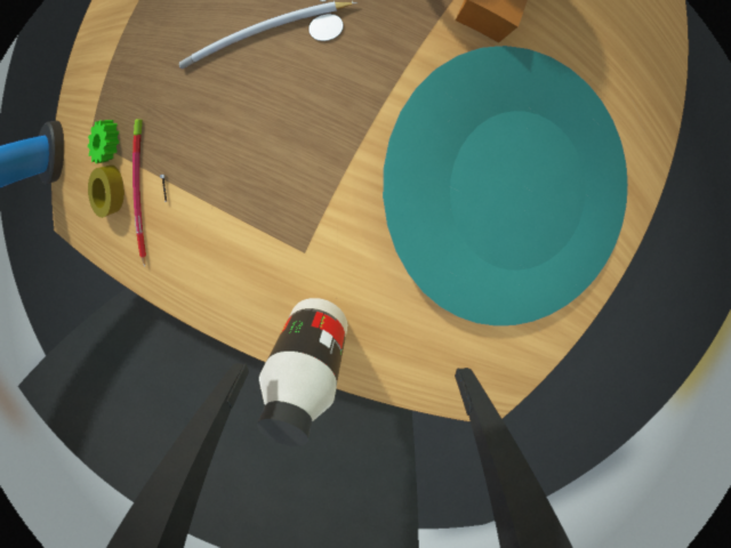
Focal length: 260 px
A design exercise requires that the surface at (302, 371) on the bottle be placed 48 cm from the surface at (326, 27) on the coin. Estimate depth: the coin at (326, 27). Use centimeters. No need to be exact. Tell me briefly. It's 12 cm away.
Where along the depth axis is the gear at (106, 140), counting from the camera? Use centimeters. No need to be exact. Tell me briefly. Roughly 14 cm.
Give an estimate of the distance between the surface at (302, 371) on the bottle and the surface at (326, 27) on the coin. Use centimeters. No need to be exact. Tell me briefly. I get 22 cm.
